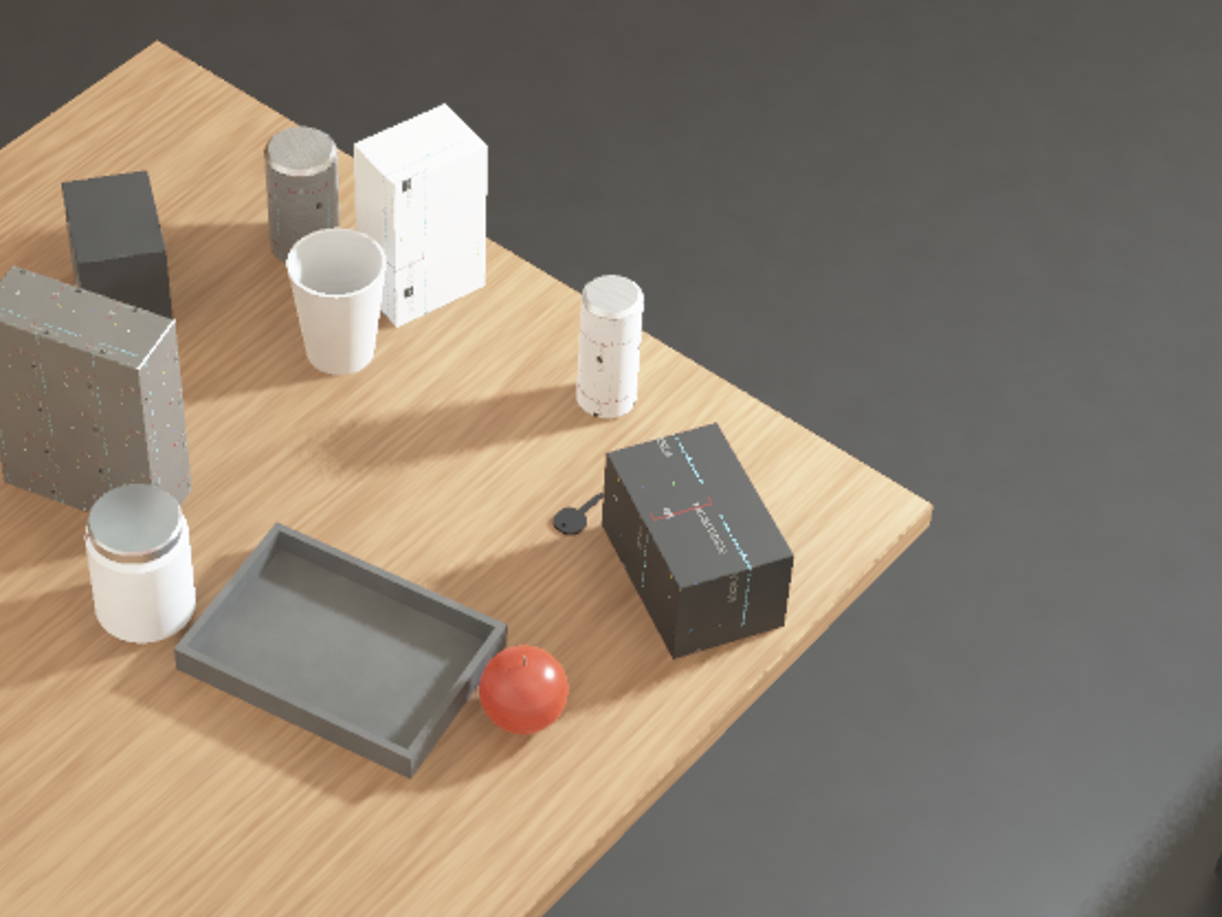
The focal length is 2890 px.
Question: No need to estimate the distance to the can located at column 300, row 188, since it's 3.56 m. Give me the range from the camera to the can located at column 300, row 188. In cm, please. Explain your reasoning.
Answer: Depth ≈ 356.0 cm (from the question)
No estimate is needed, so the answer is 356.0 cm.
